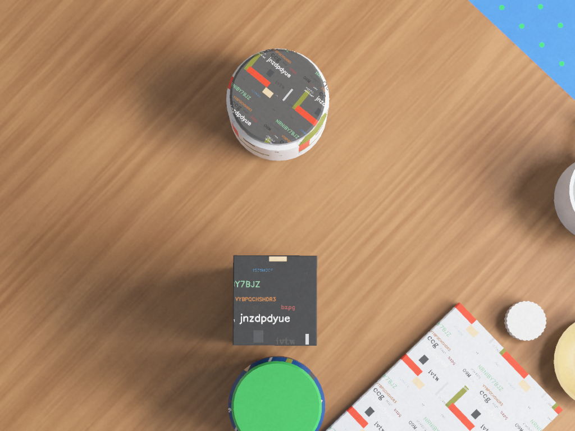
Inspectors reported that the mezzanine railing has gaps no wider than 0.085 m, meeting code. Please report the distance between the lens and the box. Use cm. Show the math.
Physical size ≈ 6.4 cm
Edge pixels: (233, 300), (316, 300)
Size in the image = 316 − 233 = 83 px
Focal length ≈ 1680 px
Distance from the camera = focal length × physical size ÷ size in the image = 1680 × 6.4 ÷ 83 = 129.5 cm
